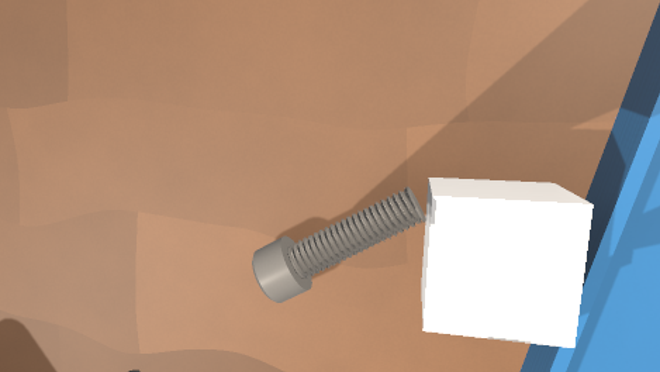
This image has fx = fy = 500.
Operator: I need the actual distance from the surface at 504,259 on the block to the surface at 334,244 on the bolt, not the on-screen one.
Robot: 4.9 cm
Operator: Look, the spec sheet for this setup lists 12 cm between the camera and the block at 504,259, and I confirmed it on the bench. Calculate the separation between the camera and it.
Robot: 12 cm
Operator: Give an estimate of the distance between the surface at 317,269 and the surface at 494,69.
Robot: 7.7 cm
